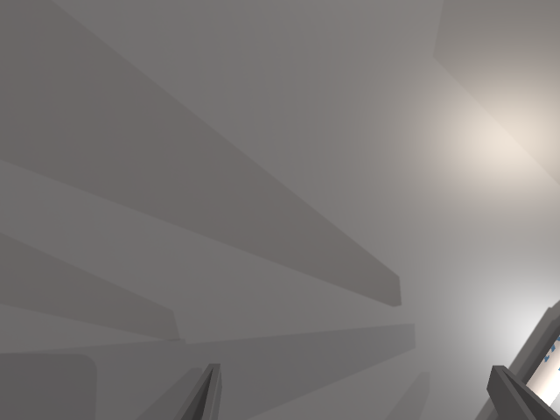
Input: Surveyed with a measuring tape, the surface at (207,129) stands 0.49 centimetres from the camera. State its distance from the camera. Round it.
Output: That 0.49 centimetres doesn't fit this picture. I'd estimate 13 centimetres.
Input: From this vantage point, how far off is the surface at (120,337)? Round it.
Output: 15 centimetres.
